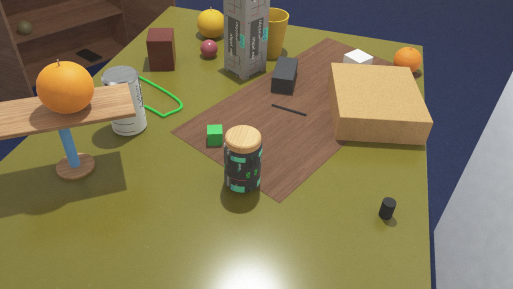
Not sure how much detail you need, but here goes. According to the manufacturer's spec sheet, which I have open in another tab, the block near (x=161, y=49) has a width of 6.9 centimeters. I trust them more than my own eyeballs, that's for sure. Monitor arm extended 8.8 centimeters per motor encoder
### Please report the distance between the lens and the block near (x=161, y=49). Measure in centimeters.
107.7 cm.

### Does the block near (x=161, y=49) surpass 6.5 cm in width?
Yes.

